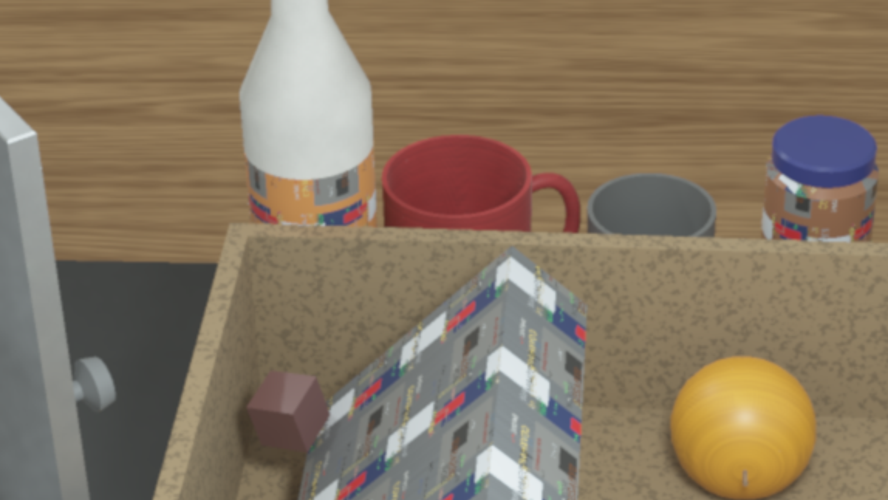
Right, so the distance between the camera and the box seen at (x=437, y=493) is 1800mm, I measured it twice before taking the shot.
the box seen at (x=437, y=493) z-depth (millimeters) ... 1800
